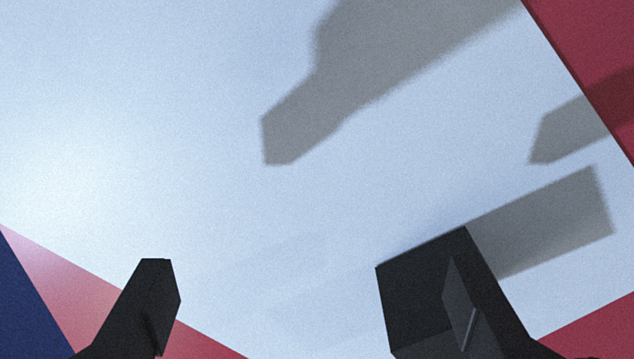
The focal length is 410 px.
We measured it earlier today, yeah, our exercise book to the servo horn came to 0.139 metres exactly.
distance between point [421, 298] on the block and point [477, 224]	0.046 metres
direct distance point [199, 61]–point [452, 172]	0.111 metres
